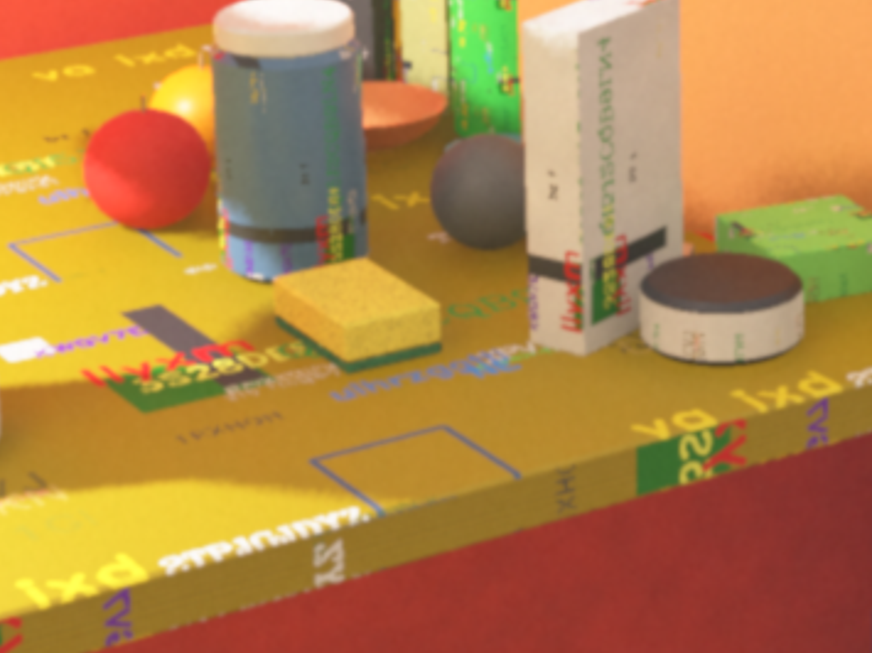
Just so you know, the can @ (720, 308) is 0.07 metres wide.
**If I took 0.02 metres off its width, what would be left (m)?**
0.05 metres

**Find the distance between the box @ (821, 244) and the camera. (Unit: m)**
around 1.41 metres

